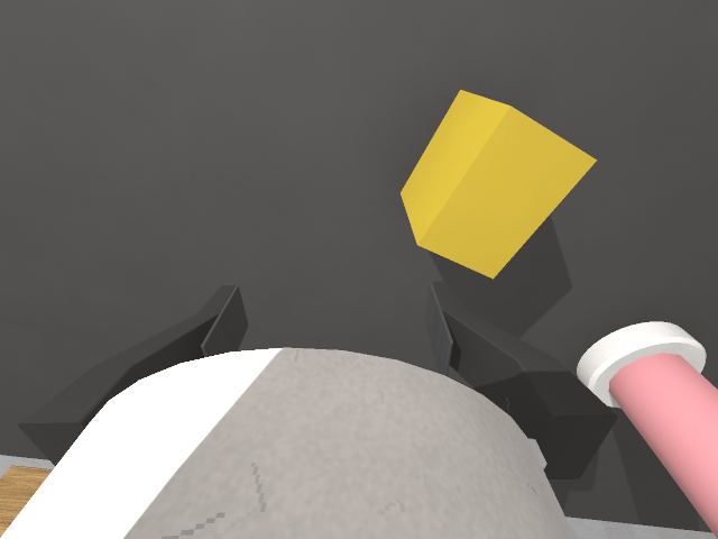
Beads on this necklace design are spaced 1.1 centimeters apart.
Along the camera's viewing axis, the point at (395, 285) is 23.9 centimeters out.
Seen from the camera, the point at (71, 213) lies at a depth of 20.4 centimeters.
